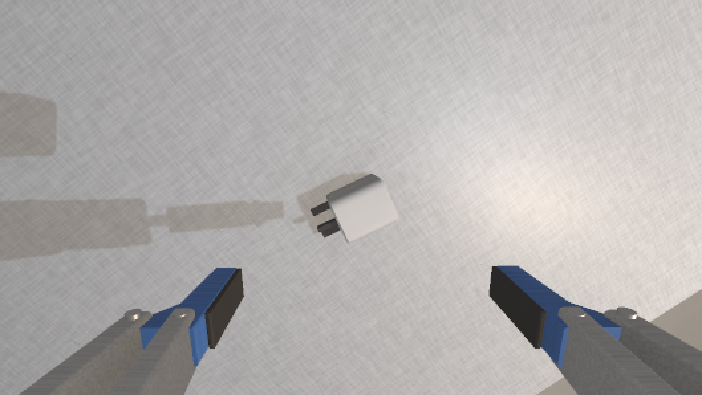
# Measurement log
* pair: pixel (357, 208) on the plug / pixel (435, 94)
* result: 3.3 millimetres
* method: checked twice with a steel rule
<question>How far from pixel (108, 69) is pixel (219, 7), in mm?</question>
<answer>~102 millimetres.</answer>
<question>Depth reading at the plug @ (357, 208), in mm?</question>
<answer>~251 millimetres.</answer>
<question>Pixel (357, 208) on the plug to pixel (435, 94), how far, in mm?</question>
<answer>That 3.3 millimetres doesn't fit this picture. I'd estimate 126 millimetres.</answer>
